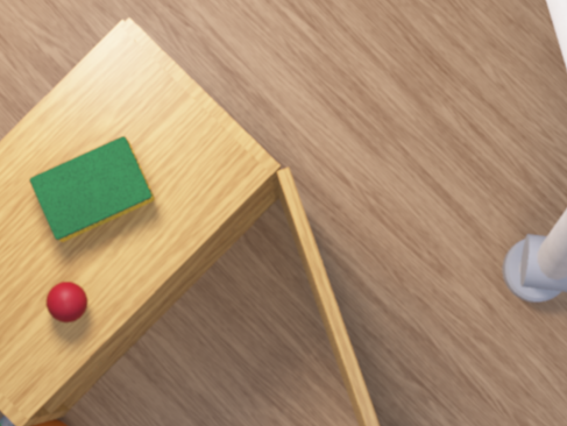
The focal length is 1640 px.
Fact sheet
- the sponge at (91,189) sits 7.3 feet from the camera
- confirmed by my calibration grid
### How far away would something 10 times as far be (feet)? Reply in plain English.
It works out to 73 feet.

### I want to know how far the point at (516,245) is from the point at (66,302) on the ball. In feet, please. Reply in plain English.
2.6 feet

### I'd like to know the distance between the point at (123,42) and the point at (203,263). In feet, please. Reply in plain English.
It comes to 1.7 feet.

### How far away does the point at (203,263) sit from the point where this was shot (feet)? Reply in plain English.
The depth is 8.8 feet.

